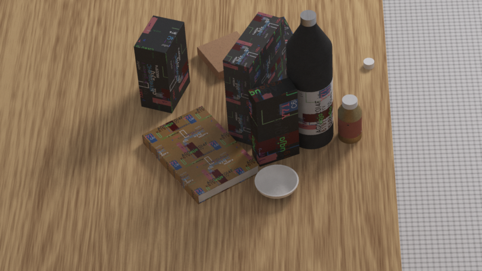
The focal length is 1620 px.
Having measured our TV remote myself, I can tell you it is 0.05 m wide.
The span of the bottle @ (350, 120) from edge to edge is 0.05 m.
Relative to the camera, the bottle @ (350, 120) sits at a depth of 3.16 m.
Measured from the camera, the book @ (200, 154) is 3.17 m away.
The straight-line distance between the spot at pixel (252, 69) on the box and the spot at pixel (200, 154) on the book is 0.21 m.
